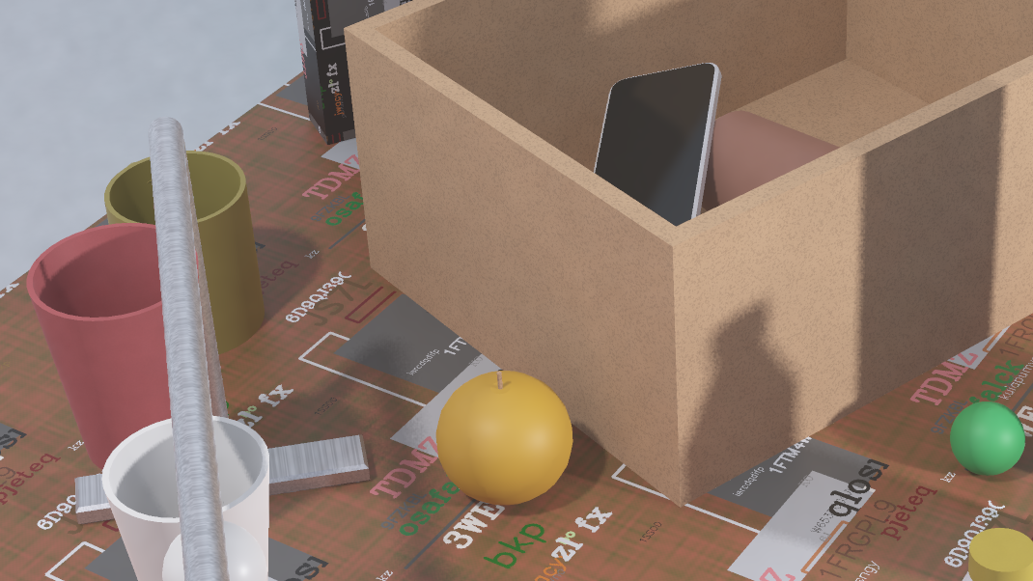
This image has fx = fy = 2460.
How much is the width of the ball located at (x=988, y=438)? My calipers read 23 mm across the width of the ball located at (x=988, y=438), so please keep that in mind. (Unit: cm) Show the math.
Physical size ≈ 2.3 cm (your figure)
So the width is 2.3 cm.
